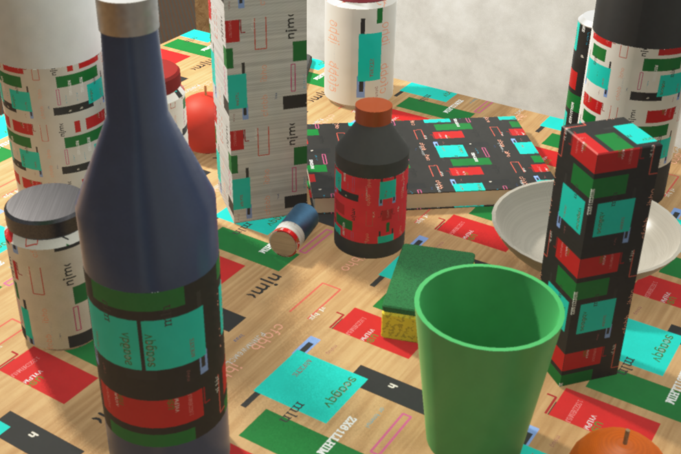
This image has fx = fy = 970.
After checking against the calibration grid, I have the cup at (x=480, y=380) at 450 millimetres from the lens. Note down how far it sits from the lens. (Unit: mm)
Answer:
450 millimetres
